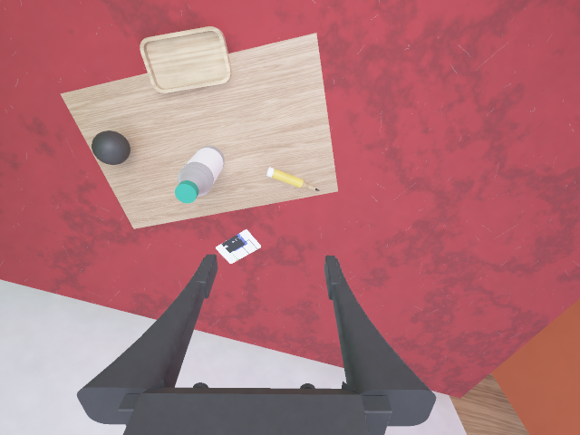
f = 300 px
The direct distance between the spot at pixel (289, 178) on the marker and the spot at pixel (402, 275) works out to 36 centimeters.
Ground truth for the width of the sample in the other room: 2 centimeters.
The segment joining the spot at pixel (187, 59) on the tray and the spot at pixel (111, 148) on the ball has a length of 19 centimeters.
